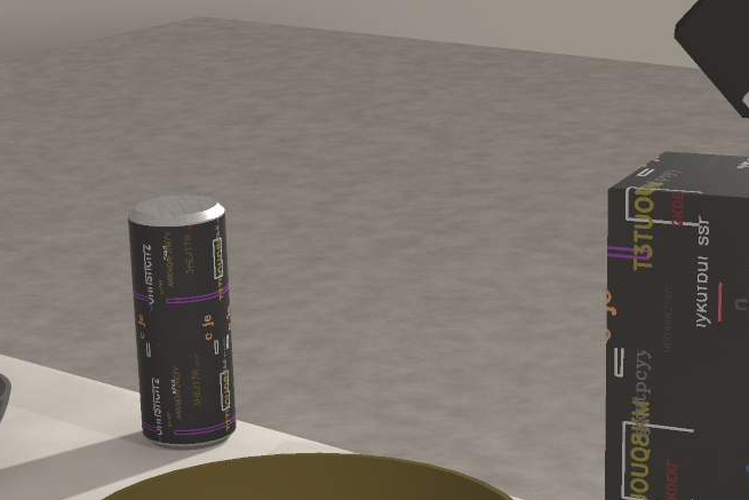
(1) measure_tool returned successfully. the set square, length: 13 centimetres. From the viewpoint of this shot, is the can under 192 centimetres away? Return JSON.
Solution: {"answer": true}
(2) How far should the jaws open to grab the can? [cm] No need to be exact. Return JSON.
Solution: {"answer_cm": 5}
